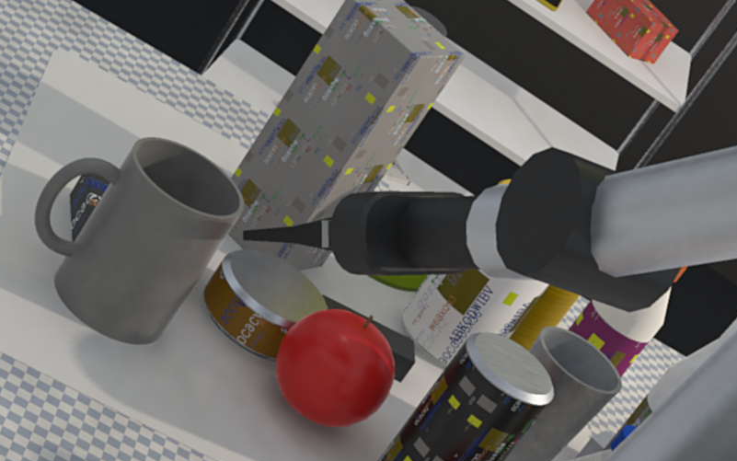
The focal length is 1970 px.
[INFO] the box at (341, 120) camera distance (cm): 138.9
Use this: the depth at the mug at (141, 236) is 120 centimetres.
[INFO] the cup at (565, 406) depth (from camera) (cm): 130.9
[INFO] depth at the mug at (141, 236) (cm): 120
